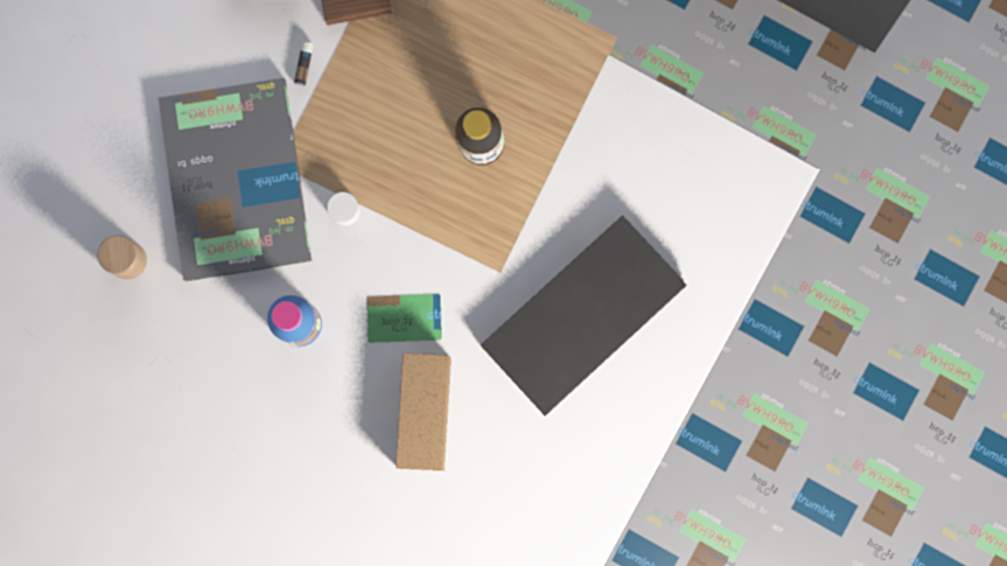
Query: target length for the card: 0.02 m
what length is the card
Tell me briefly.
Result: 0.09 m end to end.
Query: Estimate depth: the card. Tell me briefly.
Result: Maybe 2.49 m.
